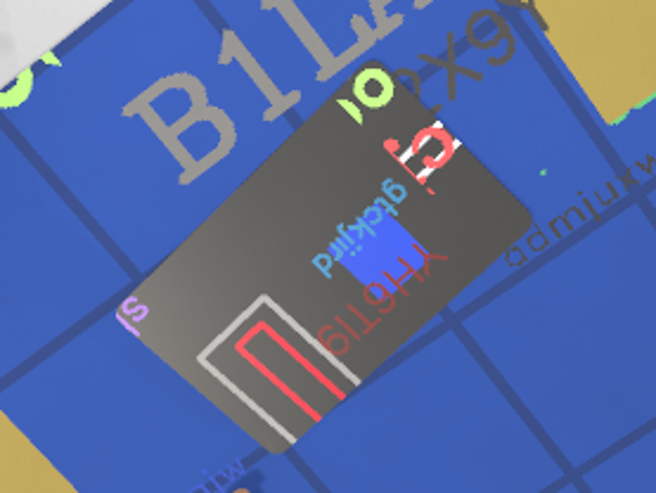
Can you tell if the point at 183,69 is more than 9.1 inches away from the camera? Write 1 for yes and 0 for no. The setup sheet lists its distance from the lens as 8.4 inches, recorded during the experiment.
0

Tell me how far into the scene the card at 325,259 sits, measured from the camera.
Approximately 8.8 inches

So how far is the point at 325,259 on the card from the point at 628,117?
Approximately 2.4 inches

